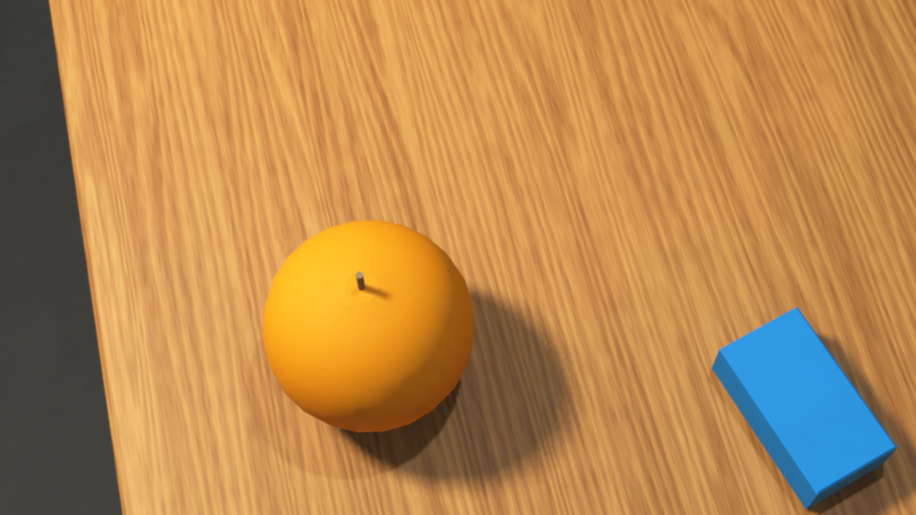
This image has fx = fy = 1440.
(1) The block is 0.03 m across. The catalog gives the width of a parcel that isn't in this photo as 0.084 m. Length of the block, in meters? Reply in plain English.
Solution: 0.049 m end to end.
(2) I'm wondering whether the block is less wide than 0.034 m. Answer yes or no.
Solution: yes
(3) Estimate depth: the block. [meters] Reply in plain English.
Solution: That's 0.404 m.
